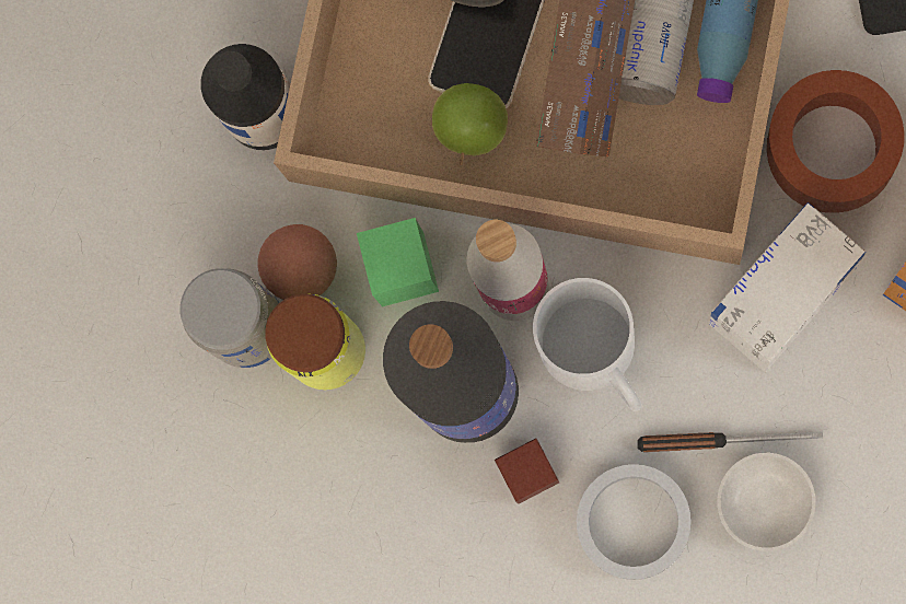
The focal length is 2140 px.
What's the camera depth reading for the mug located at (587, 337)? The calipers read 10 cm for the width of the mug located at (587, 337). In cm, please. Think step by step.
Actual size = 10.0 cm (as stated)
Edge pixels: (539, 351), (634, 342)
Apparent size = sqrt((634 - 539)^2 + (351 - 342)^2) = 95 px
Depth = focal length * actual size / apparent size = 2140 * 10.0 / 95 = 225.3 cm
